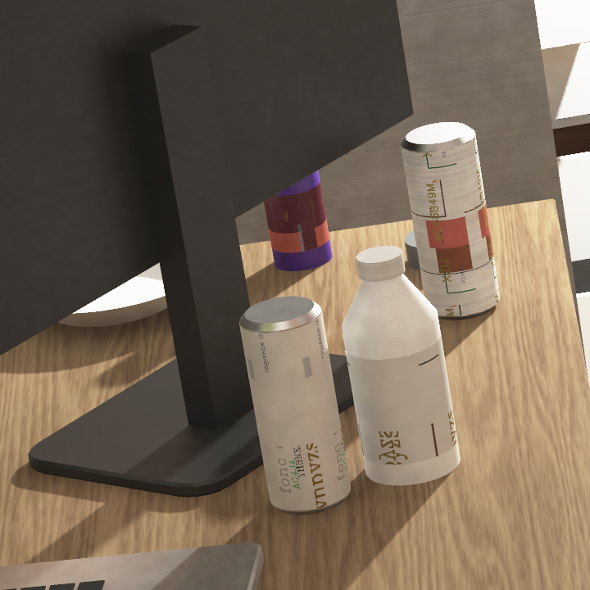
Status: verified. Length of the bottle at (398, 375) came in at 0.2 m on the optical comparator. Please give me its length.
0.2 m end to end.
